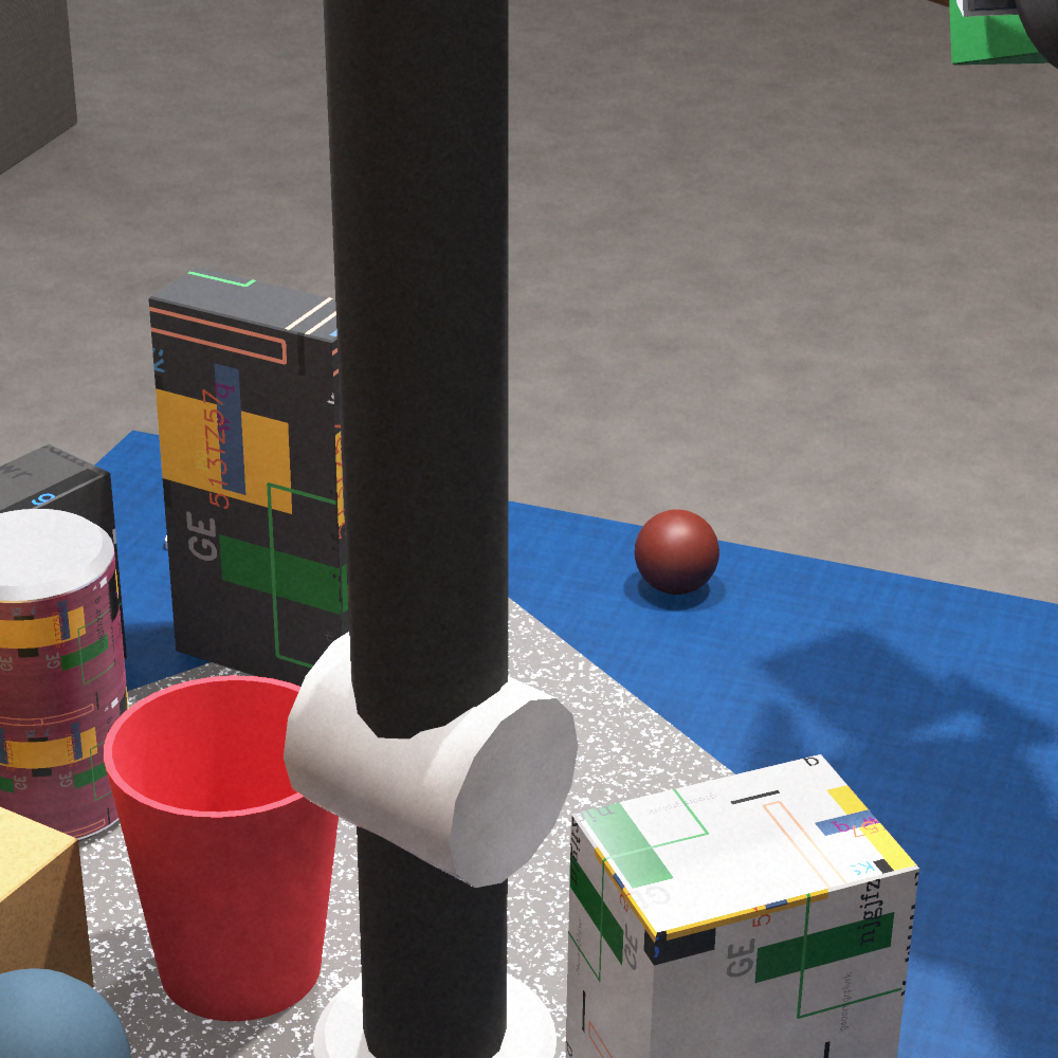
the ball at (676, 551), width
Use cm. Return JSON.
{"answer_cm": 3.9}
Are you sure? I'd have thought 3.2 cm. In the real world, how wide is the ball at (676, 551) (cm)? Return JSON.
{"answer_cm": 3.9}
